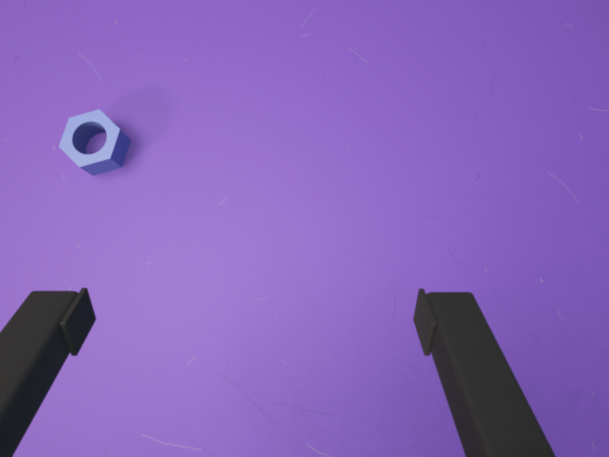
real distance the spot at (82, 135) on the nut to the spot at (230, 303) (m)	0.137
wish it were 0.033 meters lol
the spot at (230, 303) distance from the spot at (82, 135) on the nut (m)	0.137
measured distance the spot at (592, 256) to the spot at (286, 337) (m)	0.183
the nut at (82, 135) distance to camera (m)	0.28
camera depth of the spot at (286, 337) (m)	0.262
